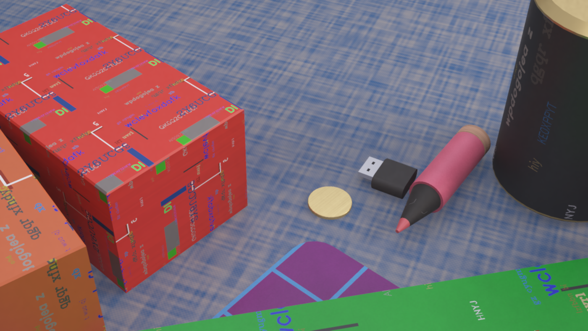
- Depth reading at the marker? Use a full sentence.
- In camera coordinates, the marker has a depth of 39.3 centimeters.
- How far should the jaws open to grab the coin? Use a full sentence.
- The coin measures 2.2 centimeters across.
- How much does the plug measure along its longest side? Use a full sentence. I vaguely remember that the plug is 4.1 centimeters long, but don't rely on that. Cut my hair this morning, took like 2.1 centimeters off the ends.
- The overall length of the plug works out to 2.8 centimeters.
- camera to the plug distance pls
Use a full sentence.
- The camera is separated from the plug by 40.6 centimeters.
